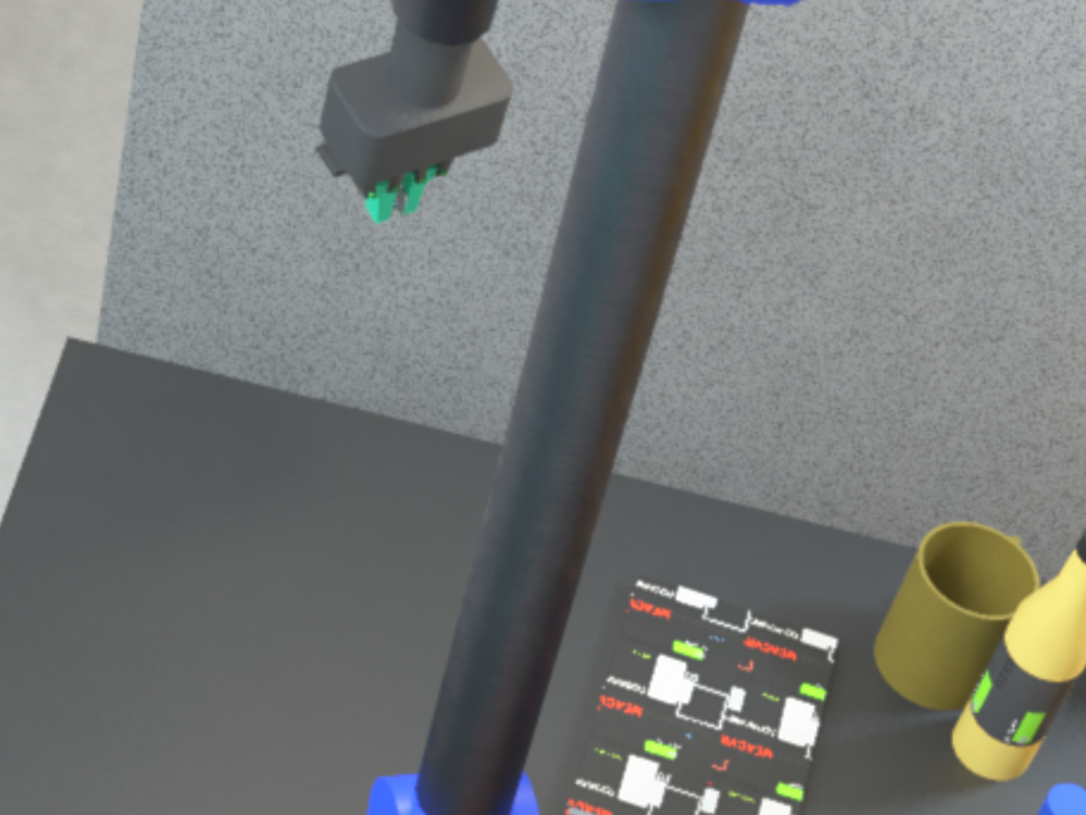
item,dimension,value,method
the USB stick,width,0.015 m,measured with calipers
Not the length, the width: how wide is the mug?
0.08 m
